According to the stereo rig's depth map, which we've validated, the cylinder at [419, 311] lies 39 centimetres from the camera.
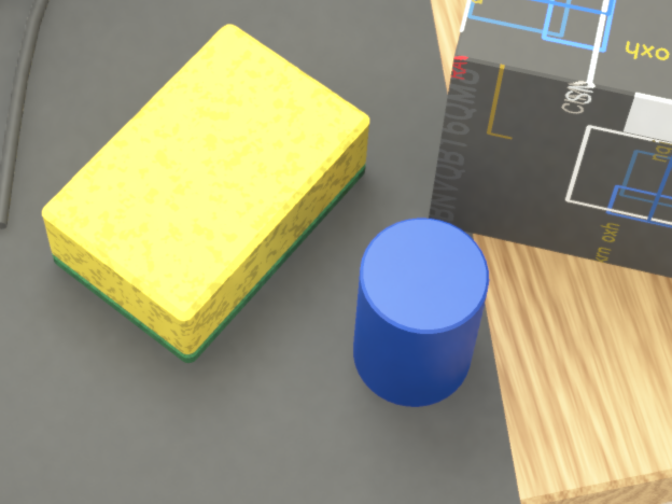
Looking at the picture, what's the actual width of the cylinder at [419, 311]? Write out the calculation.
Depth = 39.0 cm (as stated)
Endpoints: (358, 300), (479, 324)
Span in pixels = sqrt((479 - 358)**2 + (324 - 300)**2) = 123 px
Focal length ~ 1780 px
Physical span = depth * span in pixels / focal length = 39.0 * 123 / 1780 = 2.7 cm
